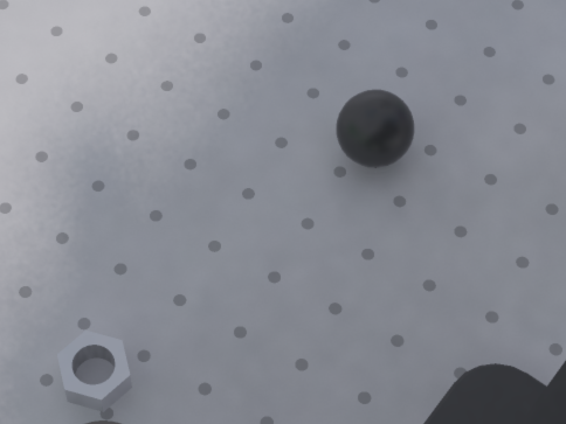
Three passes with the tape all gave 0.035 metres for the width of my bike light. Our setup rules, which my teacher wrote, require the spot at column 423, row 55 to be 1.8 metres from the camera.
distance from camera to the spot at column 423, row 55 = 0.889 metres
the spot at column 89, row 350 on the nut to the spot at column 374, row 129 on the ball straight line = 0.179 metres
